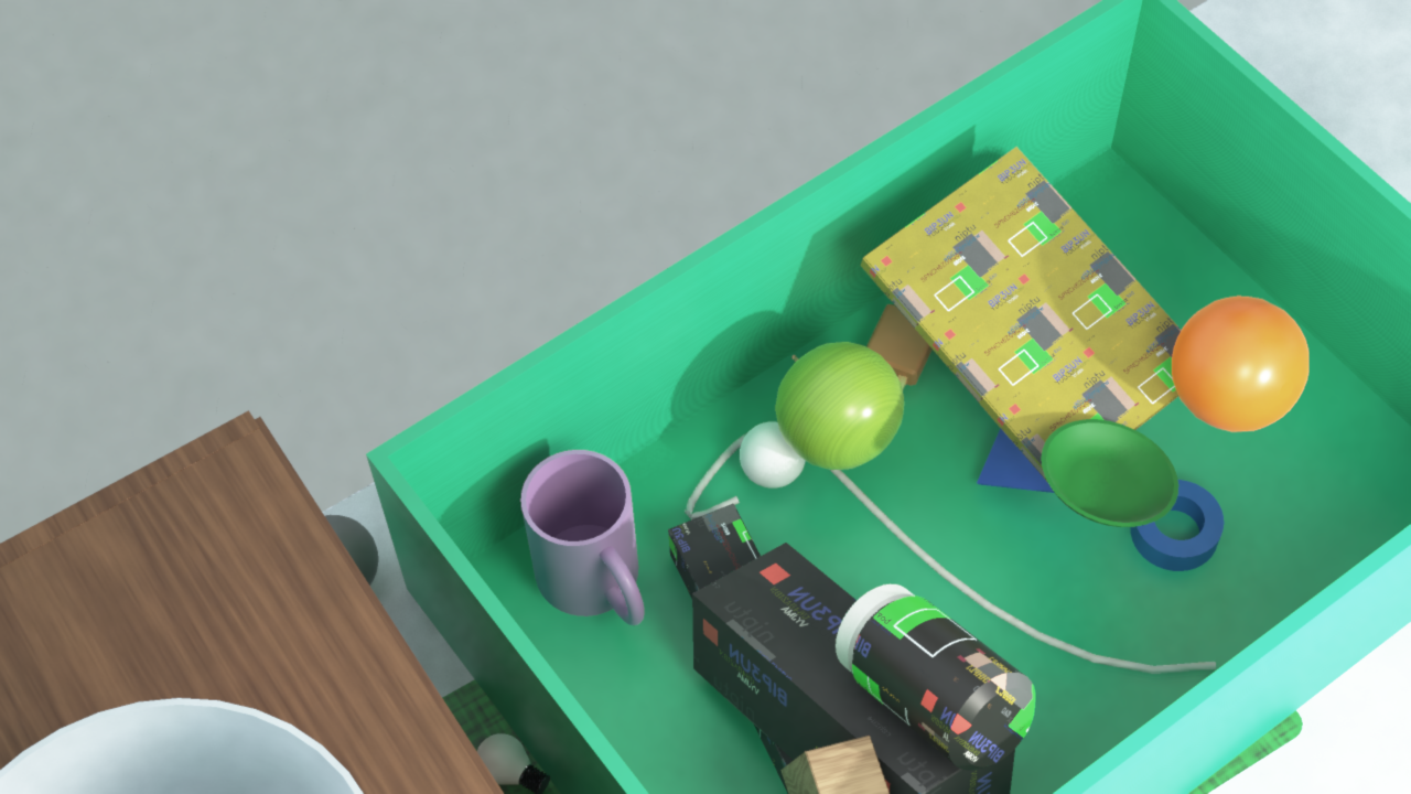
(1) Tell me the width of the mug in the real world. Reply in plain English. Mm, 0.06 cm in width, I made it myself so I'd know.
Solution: About 0.06 m, going by the photo. Is 0.06 cm a typo?
